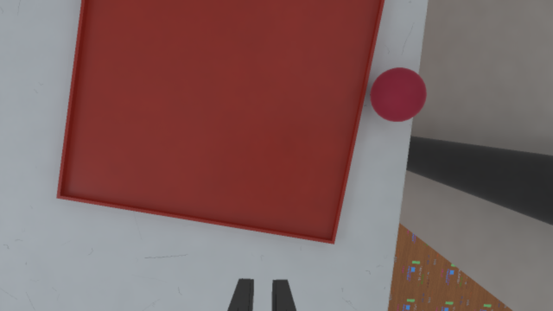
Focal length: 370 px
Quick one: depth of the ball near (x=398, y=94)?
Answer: approx. 34.1 cm
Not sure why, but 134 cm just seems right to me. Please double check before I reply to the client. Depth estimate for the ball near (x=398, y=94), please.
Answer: approx. 34.1 cm
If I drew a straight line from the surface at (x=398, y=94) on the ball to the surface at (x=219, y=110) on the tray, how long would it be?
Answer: approx. 17.7 cm
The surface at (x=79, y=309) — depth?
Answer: approx. 40.4 cm
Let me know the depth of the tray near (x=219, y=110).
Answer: approx. 38.4 cm
